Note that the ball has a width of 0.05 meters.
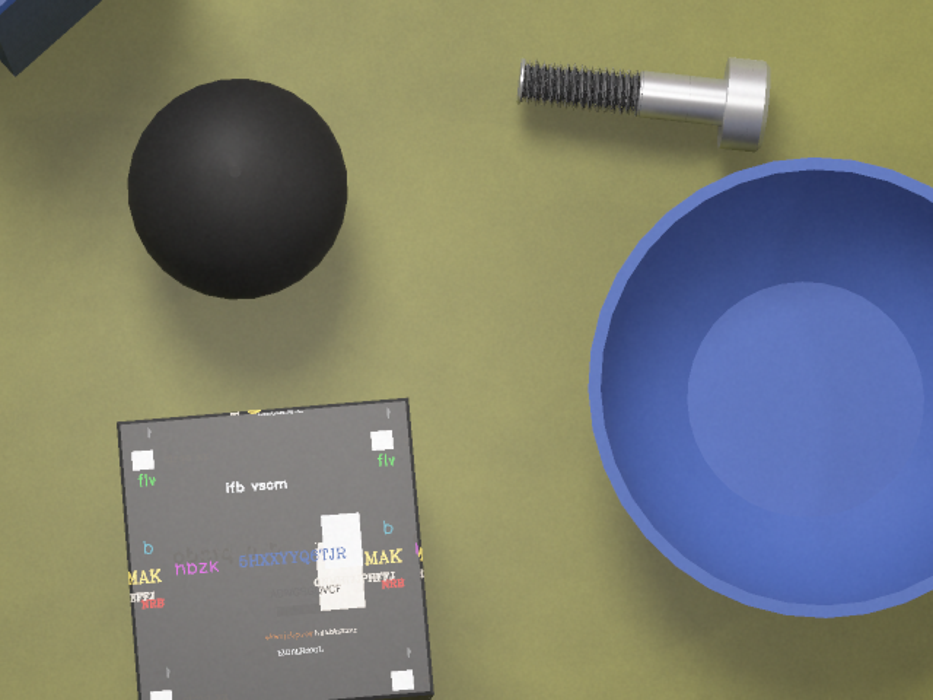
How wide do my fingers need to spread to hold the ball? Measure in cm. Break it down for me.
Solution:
Physical span ≈ 5.0 cm (your figure)
Answer: 5.0 cm
